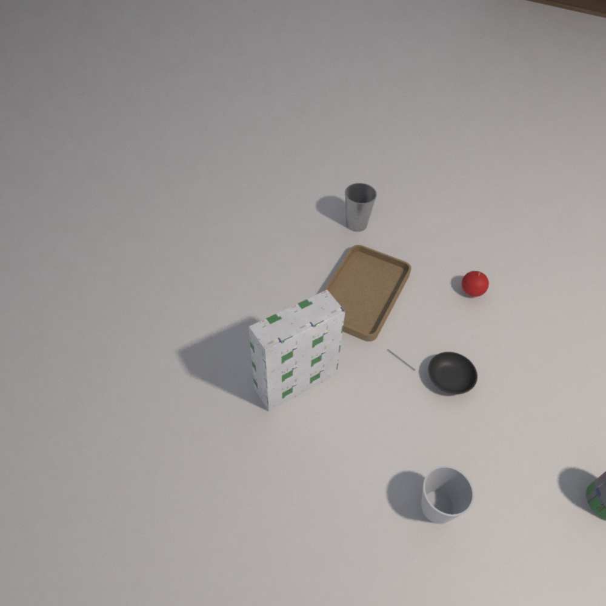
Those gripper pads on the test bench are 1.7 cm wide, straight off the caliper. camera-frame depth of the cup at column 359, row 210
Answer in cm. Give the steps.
True size: about 6.5 cm
Opposite edges: (345, 207), (372, 207)
Apparent size = 372 - 345 = 27 px
Focal length: about 540 px
Depth = focal length * true size / apparent size = 540 * 6.5 / 27 = 130.0 cm
